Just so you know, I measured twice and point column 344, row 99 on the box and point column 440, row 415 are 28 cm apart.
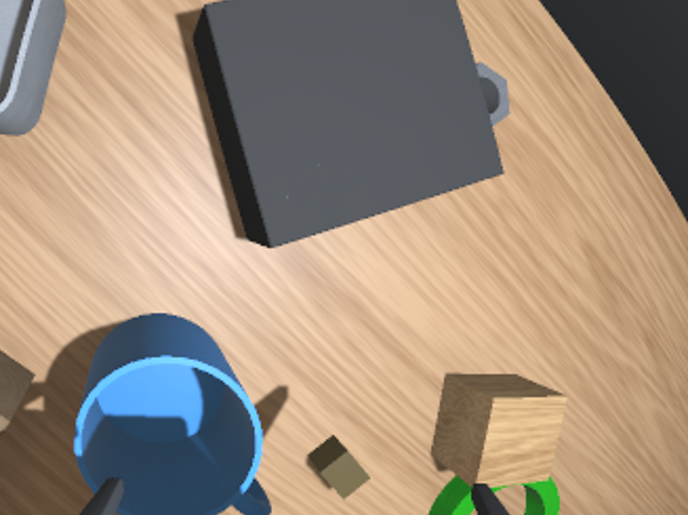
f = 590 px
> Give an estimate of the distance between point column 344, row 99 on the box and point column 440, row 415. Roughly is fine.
28 cm
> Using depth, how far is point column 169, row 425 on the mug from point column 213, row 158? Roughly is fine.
20 cm
